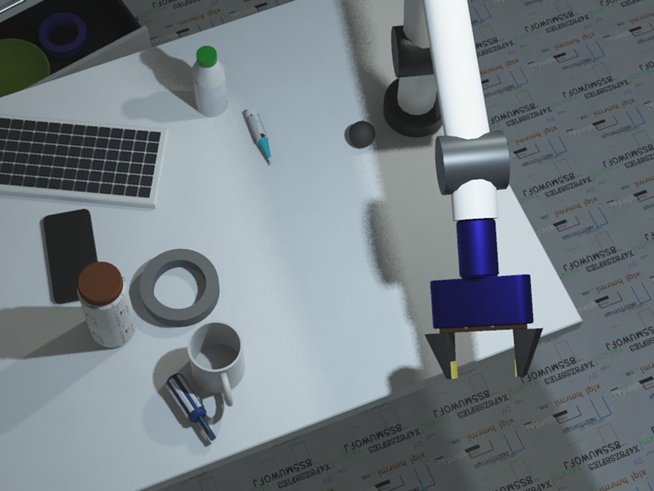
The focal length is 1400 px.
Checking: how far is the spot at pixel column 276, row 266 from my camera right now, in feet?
approximately 6.6 feet

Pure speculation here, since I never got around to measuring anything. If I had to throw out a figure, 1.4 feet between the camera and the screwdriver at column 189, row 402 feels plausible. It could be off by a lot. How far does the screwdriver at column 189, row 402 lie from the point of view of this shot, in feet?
approximately 6.2 feet

